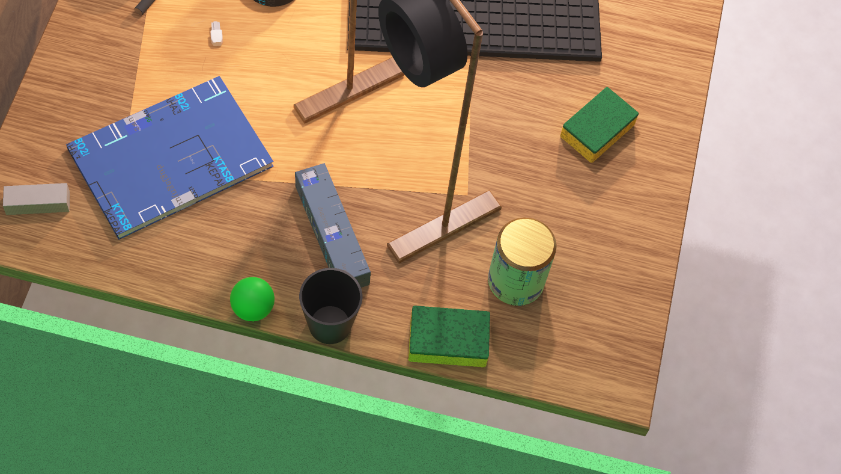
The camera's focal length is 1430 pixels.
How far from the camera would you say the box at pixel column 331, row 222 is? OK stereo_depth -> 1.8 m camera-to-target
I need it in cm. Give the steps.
Depth = 180.0 cm (your figure)
Answer: 180.0 cm
